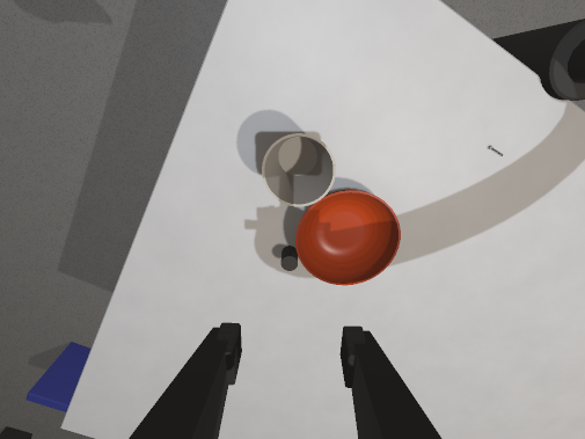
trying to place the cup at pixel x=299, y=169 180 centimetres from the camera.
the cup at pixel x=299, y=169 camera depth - 45.7 centimetres.
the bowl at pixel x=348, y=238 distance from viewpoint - 49.6 centimetres.
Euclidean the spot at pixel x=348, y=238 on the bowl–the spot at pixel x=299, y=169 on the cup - 12.9 centimetres.
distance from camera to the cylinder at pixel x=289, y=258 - 47.5 centimetres.
